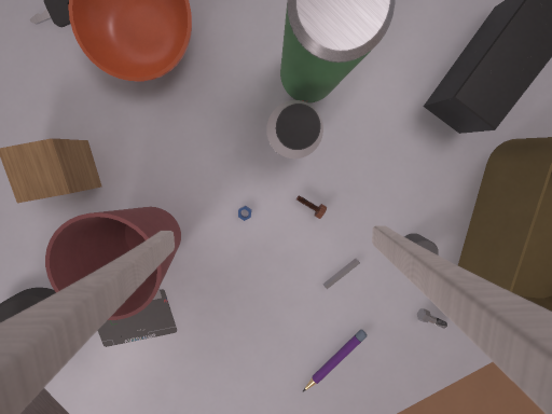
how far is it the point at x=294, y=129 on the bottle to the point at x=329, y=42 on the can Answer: 2.4 inches.
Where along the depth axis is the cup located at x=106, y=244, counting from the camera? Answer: 10.4 inches.
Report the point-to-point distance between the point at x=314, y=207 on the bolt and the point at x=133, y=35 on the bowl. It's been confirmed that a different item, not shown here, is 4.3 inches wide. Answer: 9 inches.
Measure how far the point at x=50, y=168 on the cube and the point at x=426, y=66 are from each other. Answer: 13.6 inches.
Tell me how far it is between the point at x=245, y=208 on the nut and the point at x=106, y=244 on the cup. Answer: 5.3 inches.
